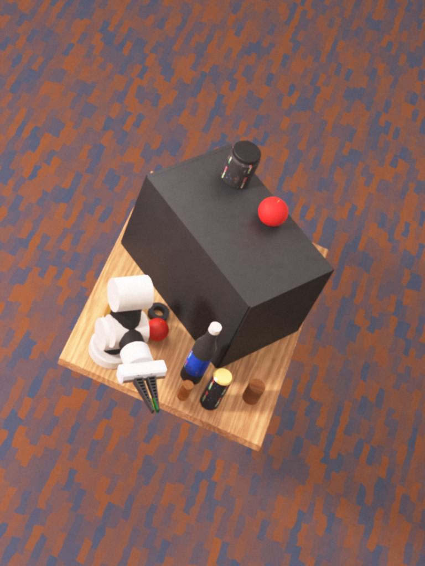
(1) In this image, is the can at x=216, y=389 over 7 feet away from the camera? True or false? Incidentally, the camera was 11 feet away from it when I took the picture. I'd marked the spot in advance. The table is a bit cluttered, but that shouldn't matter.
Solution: True.
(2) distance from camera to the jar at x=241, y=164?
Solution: 11 feet.
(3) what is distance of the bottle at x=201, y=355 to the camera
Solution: 11 feet.
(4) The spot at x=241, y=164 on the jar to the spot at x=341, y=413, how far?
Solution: 4 feet
